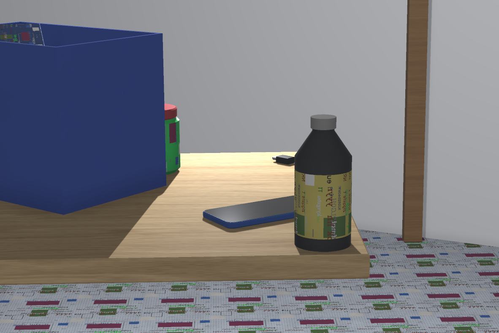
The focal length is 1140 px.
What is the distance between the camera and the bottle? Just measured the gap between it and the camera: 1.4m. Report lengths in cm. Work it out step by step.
Distance from the camera ≈ 140.0 cm (your figure)
No estimate is needed, so the answer is 140.0 cm.
